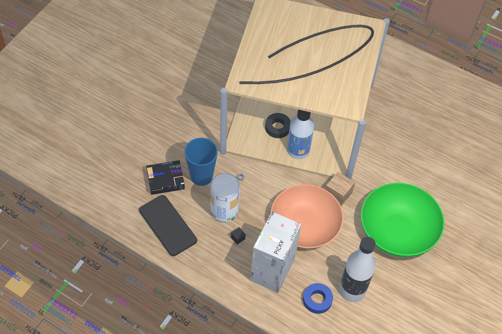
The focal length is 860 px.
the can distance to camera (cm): 193
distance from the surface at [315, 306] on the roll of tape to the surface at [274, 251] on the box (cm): 19
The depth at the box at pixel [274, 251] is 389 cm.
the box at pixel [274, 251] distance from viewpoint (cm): 389
